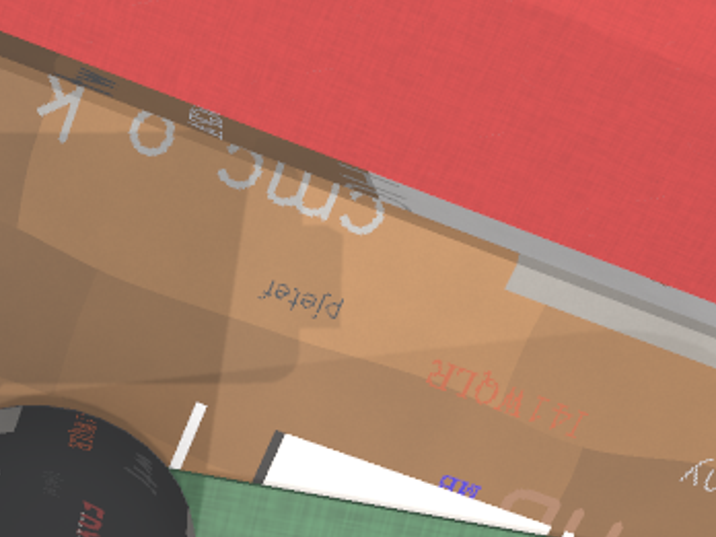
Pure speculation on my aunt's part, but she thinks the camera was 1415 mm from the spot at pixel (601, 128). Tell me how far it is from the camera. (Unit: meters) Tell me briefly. That's 1.178 m.
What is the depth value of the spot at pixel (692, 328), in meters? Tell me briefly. Roughly 0.294 m from the viewpoint.
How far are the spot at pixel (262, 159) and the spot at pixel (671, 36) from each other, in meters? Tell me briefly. Estimated: 0.95 m.
